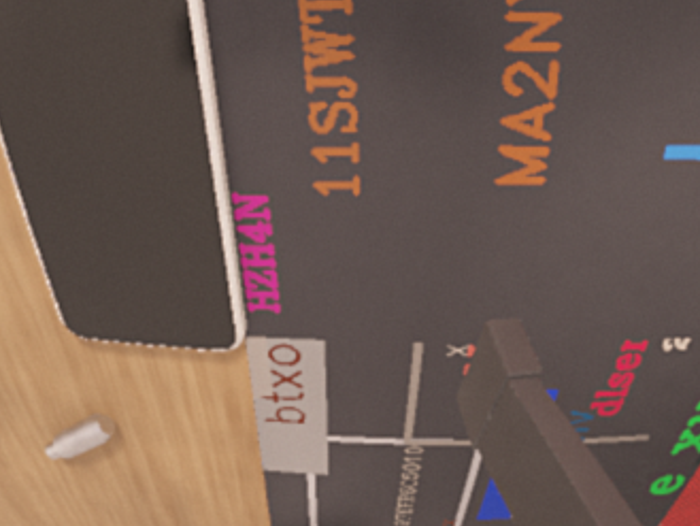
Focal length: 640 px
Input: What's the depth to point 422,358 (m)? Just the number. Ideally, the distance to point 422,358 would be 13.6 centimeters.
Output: 0.248
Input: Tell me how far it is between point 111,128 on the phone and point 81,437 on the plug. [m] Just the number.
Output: 0.167
